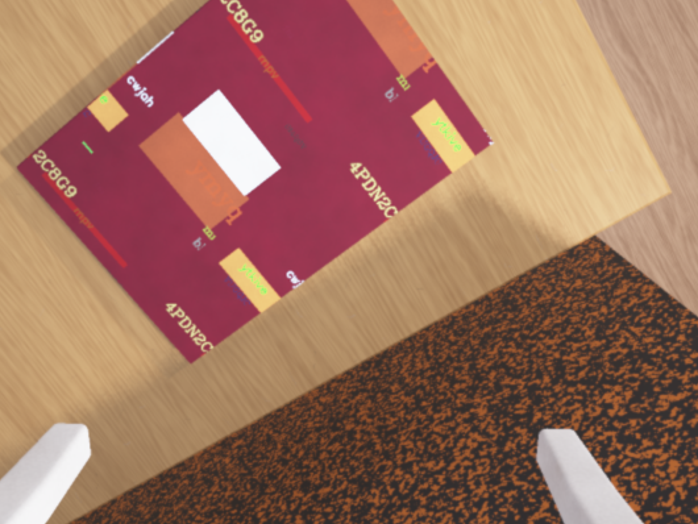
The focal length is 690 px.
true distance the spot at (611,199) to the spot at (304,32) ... 20.5 cm
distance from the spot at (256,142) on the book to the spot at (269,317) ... 11.4 cm
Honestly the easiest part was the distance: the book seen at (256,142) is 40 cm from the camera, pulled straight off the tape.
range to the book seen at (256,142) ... 40 cm
